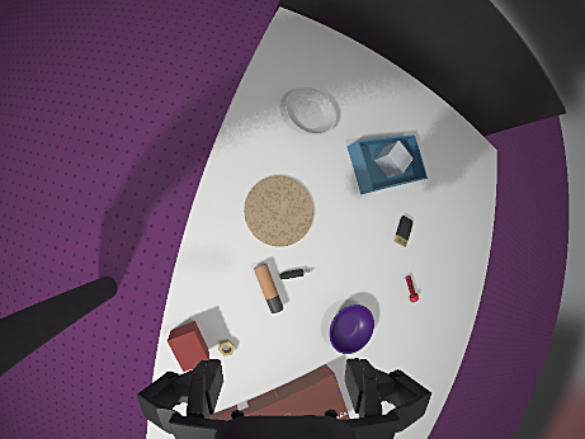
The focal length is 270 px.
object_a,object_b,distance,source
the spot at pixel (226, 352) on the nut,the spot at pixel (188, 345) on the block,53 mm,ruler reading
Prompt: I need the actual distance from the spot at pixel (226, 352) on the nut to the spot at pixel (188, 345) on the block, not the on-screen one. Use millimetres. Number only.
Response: 53

